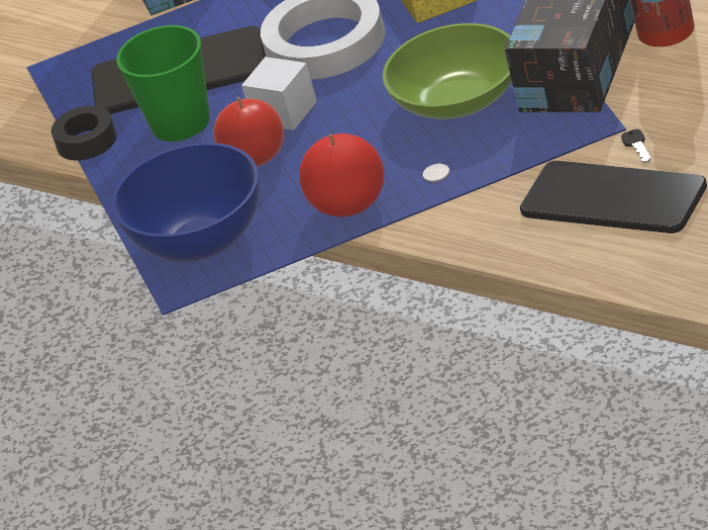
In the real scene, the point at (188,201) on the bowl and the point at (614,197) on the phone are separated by 37 centimetres, point to point.
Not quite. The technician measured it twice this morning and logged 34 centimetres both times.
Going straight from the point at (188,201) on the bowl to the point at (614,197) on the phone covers 34 centimetres.
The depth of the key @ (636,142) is 285 centimetres.
